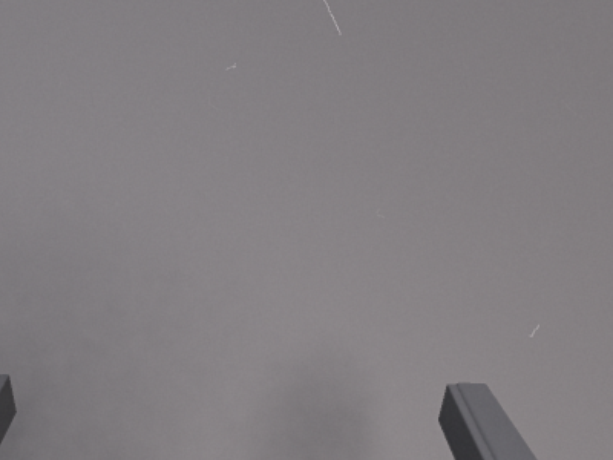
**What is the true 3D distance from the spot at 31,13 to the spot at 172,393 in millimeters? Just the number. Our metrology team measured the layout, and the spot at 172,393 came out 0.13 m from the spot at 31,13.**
130

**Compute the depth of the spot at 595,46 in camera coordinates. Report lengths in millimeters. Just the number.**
223

